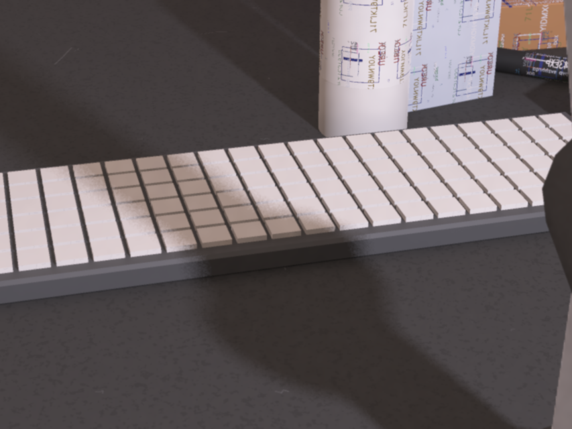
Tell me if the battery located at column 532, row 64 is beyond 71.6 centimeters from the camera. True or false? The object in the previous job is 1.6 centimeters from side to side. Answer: true
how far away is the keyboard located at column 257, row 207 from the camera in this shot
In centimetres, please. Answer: 64.5 centimeters
